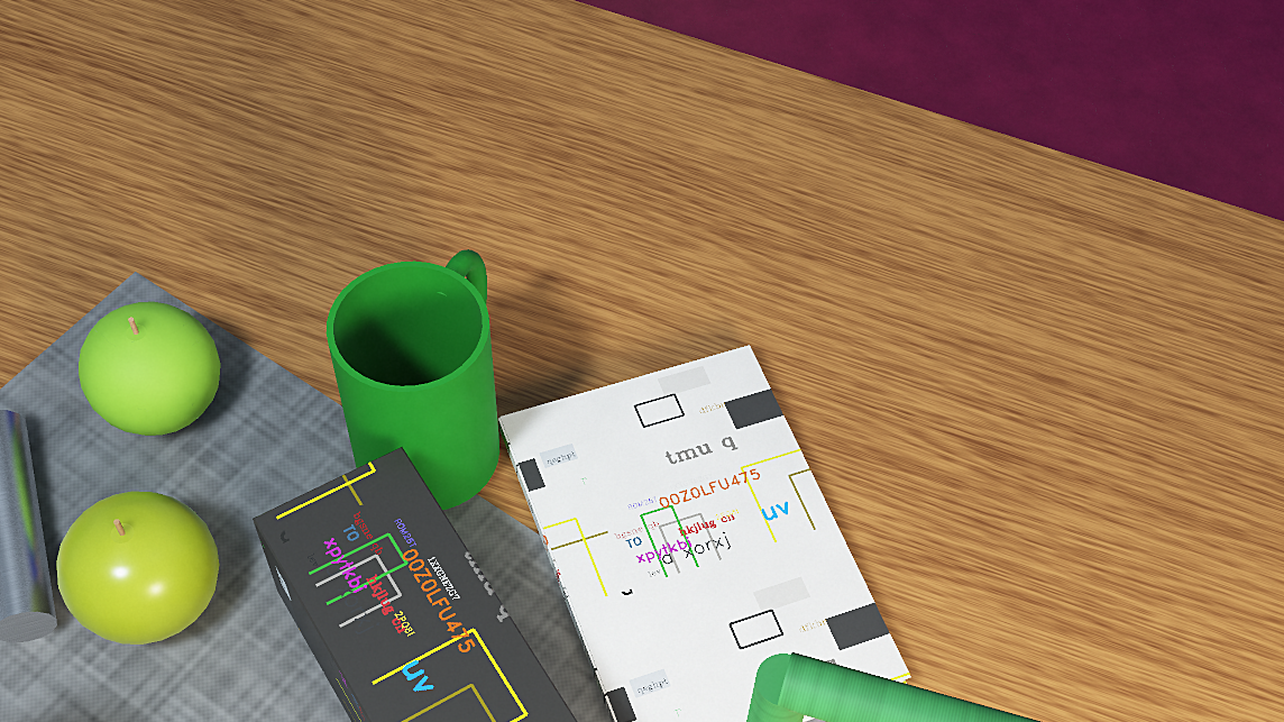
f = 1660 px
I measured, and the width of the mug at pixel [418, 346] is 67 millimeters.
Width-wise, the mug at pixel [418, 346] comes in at 67 millimeters.
